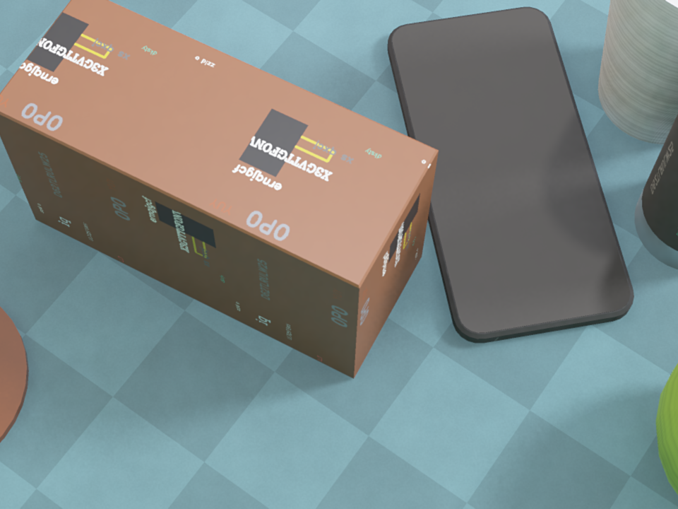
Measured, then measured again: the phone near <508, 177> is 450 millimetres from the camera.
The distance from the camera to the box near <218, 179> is 373 millimetres.
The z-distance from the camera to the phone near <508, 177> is 450 millimetres.
